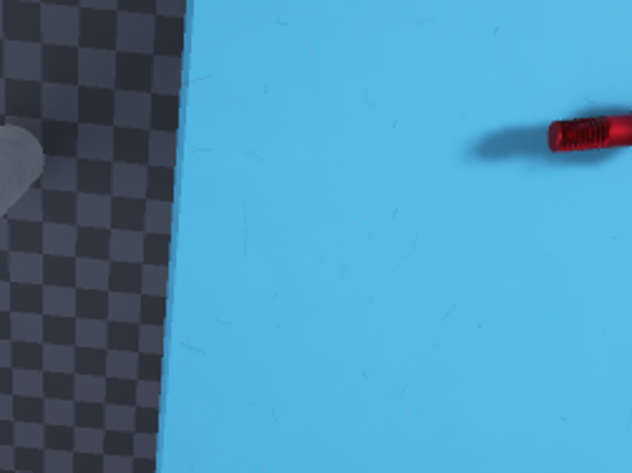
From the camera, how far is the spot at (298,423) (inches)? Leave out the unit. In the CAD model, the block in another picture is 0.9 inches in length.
9.1
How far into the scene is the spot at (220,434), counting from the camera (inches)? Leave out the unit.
9.1
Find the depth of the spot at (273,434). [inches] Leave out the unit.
9.1
